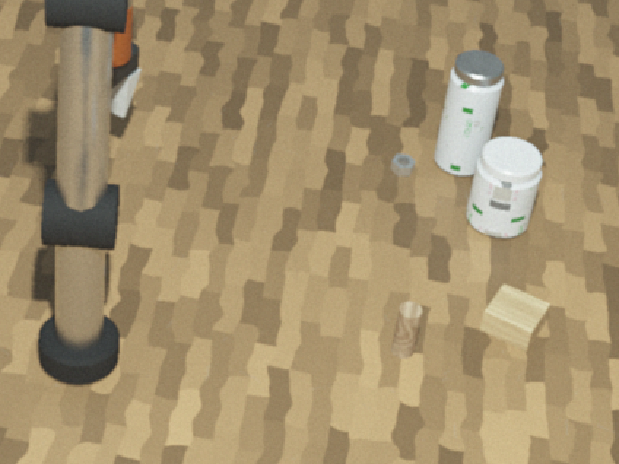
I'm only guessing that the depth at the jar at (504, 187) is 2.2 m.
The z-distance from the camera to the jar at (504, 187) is 1.8 m.
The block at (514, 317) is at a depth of 1.7 m.
